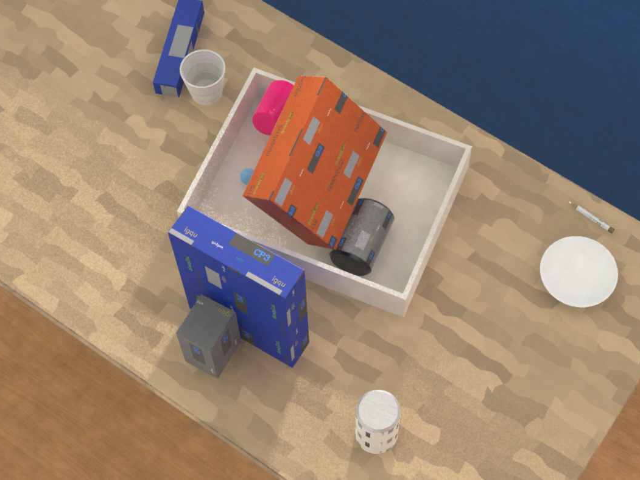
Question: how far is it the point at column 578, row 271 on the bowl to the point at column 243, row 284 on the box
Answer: 0.6 m.

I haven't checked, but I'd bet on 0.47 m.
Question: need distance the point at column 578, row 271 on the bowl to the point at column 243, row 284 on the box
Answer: 0.6 m.

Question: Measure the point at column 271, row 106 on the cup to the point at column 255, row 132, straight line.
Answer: 0.1 m.

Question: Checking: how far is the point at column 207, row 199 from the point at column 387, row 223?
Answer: 0.32 m.

